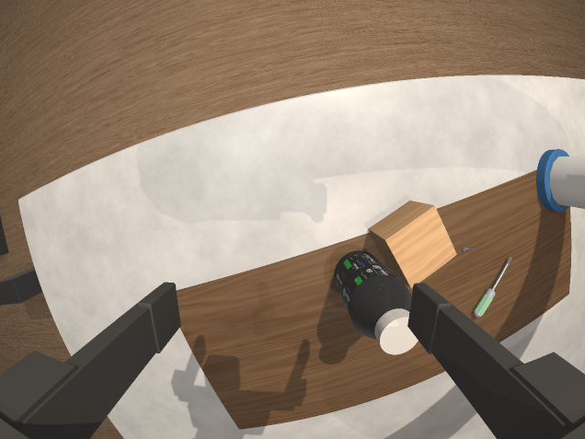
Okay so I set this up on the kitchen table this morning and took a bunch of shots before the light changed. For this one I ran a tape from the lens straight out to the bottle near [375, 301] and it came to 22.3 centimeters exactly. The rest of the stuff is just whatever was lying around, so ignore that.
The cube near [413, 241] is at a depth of 27.6 centimeters.
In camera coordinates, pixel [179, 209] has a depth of 33.5 centimeters.
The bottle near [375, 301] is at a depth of 22.3 centimeters.
